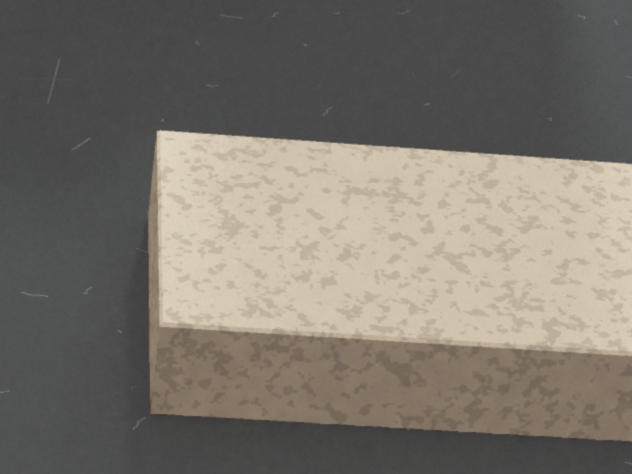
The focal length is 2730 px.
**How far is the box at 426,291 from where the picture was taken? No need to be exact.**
Roughly 66 cm

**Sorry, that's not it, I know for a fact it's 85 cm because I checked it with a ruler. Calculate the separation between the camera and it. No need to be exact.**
85 cm

